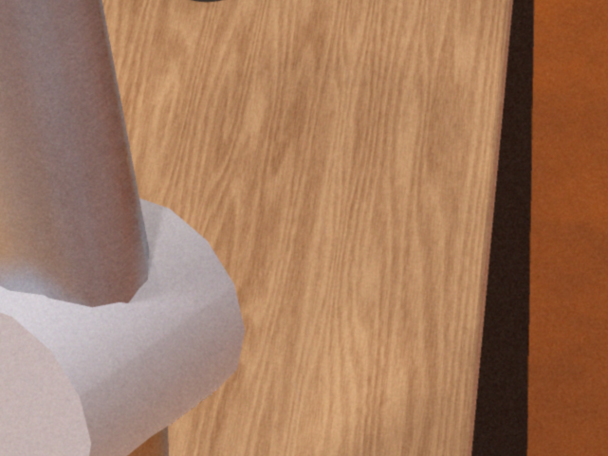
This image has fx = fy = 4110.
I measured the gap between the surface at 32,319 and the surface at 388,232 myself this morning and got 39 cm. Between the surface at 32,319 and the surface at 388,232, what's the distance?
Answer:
39 cm
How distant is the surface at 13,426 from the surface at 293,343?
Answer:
29 cm
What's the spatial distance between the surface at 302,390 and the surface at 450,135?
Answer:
22 cm
